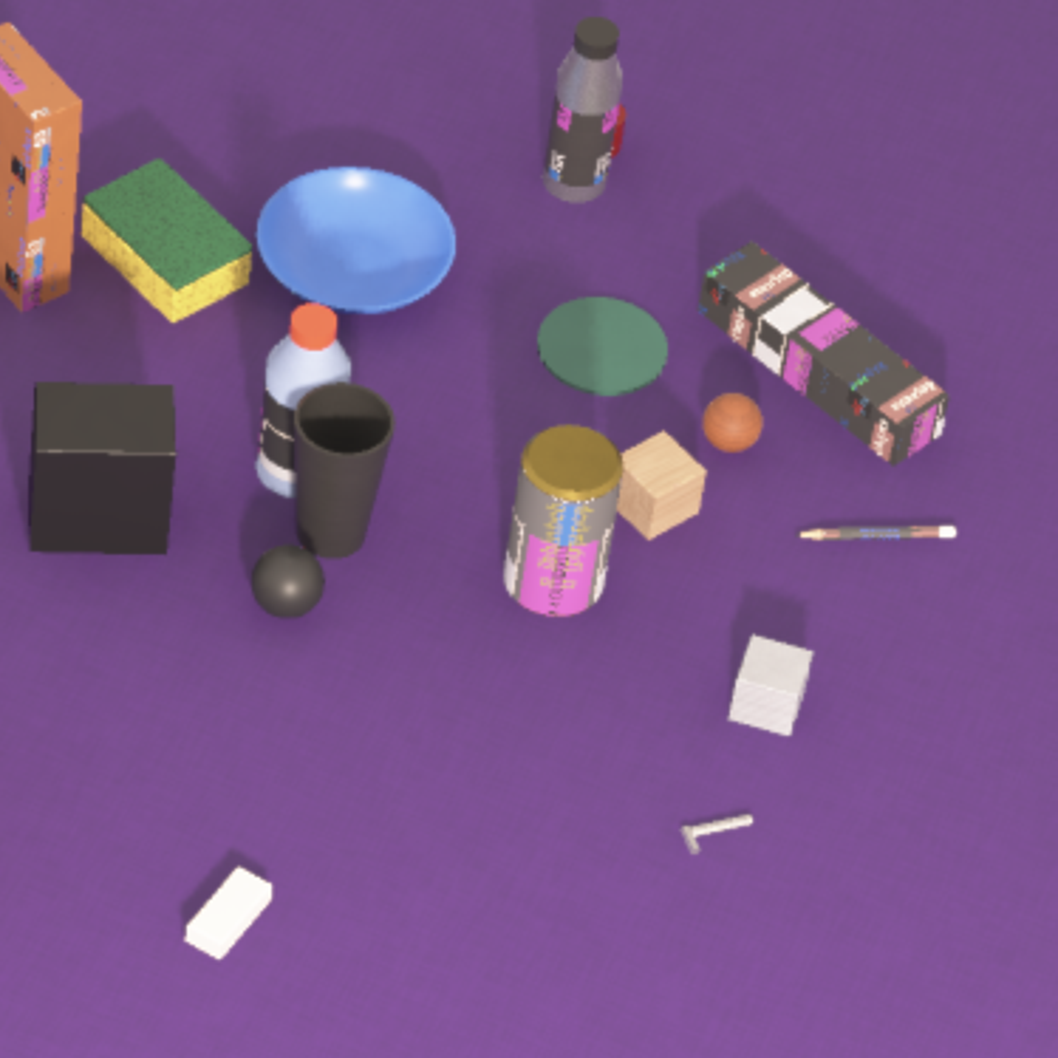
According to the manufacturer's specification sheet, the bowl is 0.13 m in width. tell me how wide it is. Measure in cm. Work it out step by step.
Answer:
True span ≈ 13.0 cm (as stated)
No estimate is needed, so the answer is 13.0 cm.
